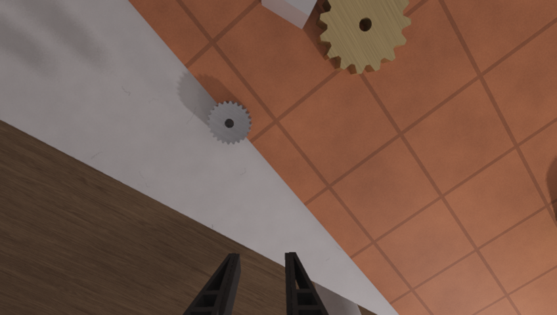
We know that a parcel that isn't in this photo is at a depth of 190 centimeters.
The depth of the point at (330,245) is 18 centimeters.
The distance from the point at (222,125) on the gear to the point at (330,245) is 12 centimeters.
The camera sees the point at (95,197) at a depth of 99 centimeters.
